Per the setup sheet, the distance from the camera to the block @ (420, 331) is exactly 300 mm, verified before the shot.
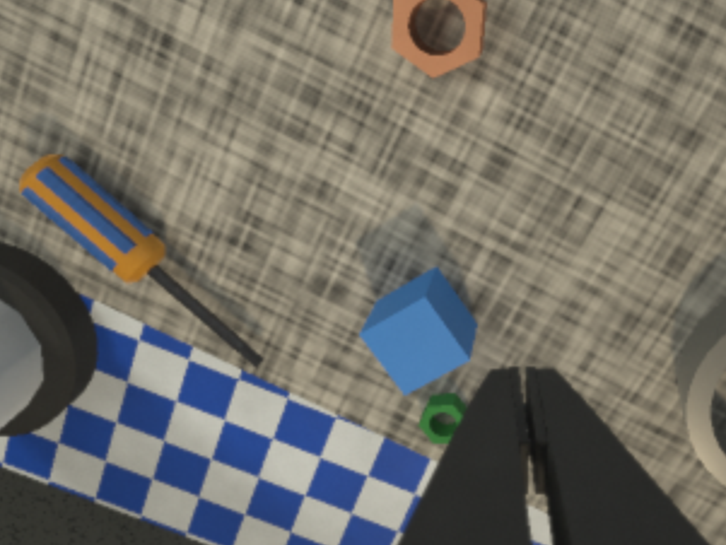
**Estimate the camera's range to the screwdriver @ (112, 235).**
326 mm

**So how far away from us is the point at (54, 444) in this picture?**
404 mm

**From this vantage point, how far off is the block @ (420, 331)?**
300 mm

